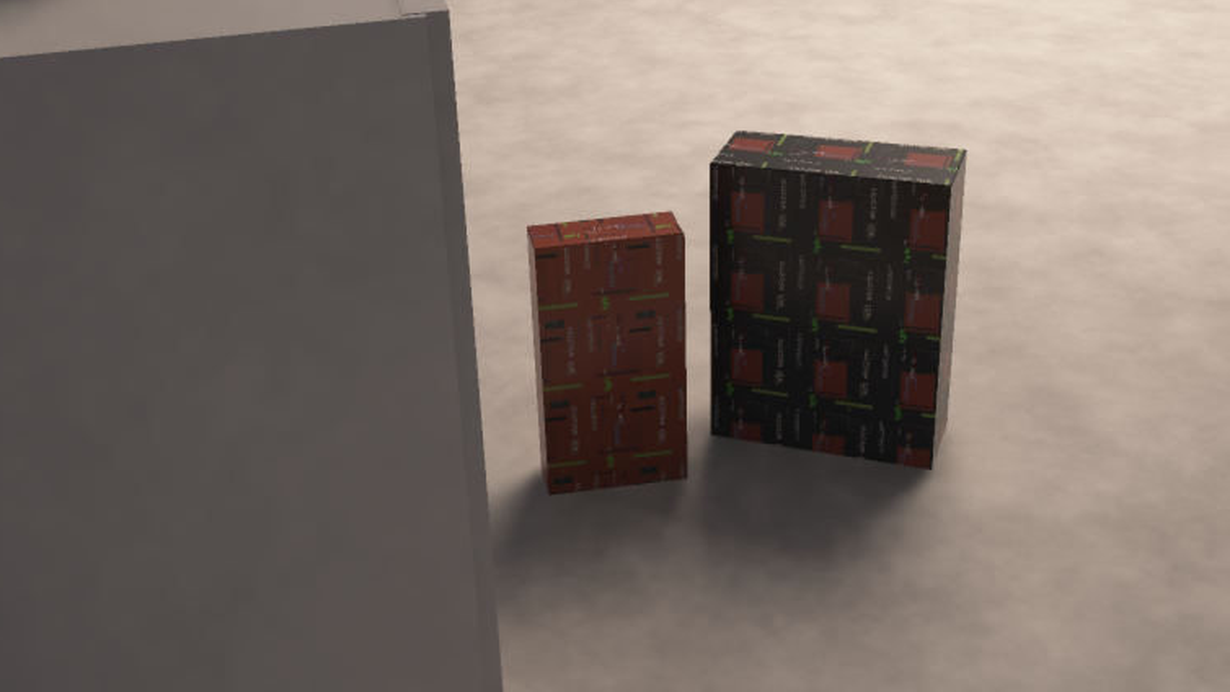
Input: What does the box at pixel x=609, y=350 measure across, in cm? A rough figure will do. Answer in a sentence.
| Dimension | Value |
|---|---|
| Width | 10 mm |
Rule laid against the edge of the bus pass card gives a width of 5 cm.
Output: About 10 cm, going by the photo. Is 10 mm a typo?
